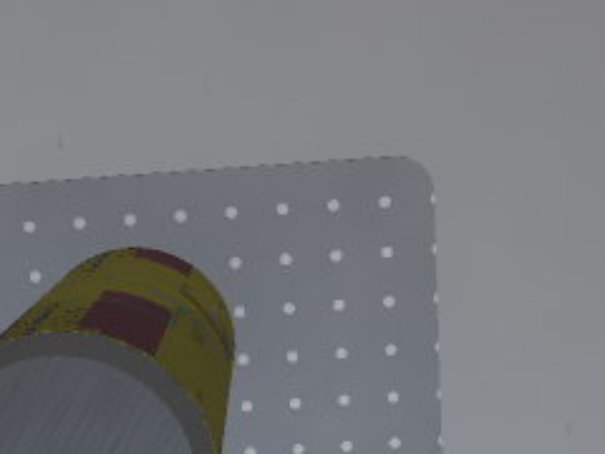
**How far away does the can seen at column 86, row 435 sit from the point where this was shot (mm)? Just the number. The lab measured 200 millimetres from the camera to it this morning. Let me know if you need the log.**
200

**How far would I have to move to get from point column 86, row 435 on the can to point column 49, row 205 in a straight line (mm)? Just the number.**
131

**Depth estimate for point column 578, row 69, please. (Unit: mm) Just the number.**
317

